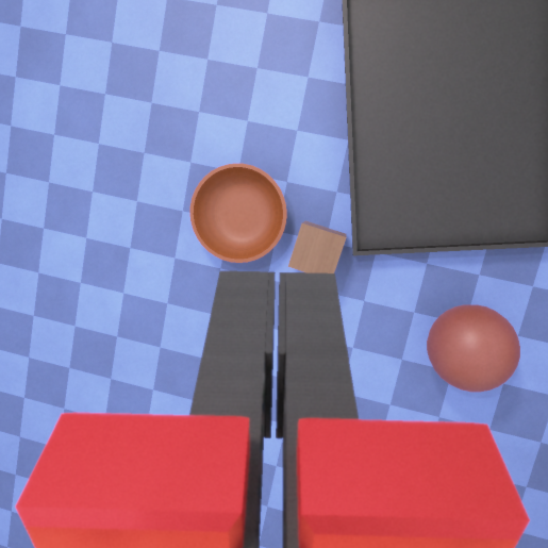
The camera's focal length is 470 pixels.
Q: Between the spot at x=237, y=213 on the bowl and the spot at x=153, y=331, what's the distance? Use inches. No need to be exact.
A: ~5 in
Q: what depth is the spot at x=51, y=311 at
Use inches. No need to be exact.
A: ~18 in
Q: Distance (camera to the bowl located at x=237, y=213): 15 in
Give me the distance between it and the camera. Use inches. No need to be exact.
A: 15 in
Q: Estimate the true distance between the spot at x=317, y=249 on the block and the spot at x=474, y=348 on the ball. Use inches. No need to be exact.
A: ~5 in
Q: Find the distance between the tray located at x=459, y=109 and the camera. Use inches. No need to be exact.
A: ~14 in
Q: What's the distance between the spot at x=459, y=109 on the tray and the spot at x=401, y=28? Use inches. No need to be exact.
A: ~3 in
